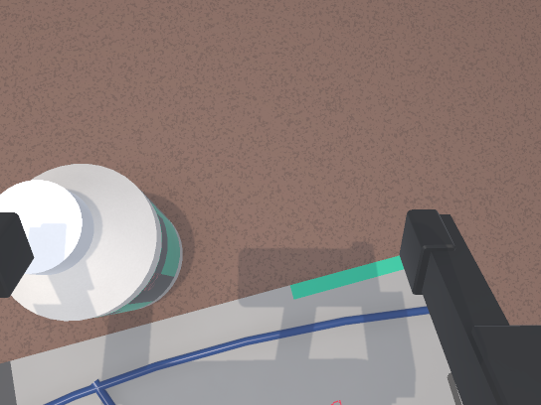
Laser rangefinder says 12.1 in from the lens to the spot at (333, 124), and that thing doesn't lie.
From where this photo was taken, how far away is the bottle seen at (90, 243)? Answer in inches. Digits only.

6.4

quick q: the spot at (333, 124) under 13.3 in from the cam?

Yes

